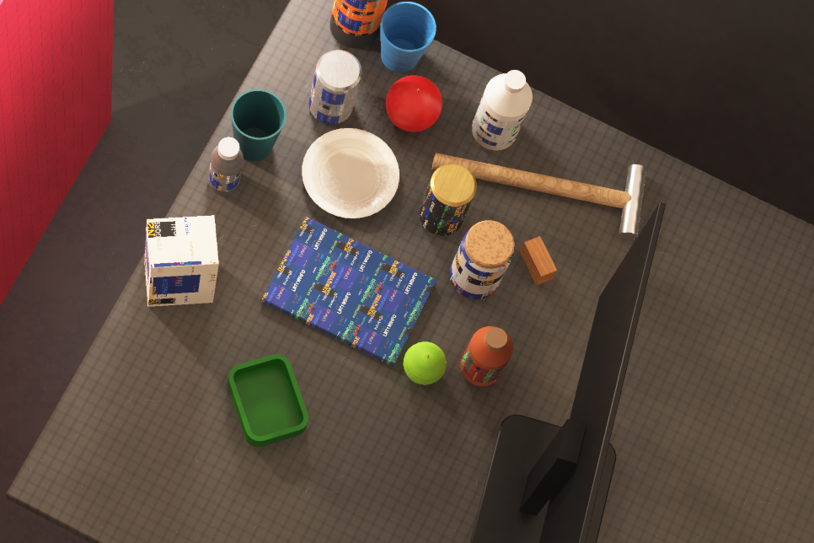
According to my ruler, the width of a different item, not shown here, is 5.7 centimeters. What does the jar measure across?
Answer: Around 7 centimeters.
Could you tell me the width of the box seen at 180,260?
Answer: Around 10 centimeters.
